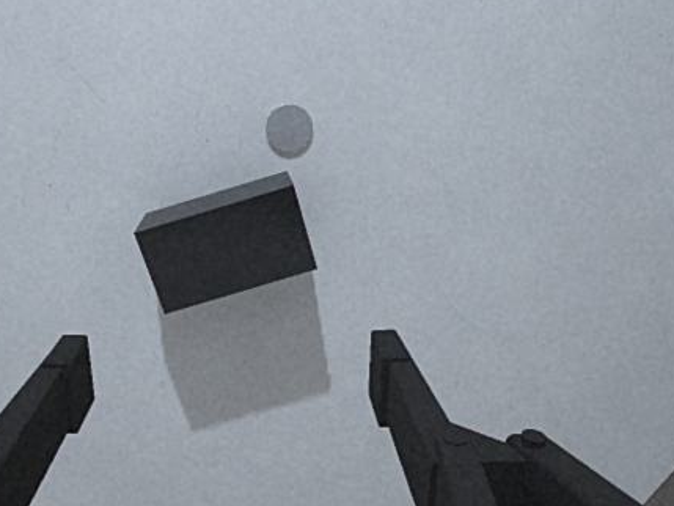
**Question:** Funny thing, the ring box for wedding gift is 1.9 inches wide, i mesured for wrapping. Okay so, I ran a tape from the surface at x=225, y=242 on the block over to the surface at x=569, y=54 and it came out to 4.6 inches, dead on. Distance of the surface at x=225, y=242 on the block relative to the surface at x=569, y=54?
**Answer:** 4.6 inches

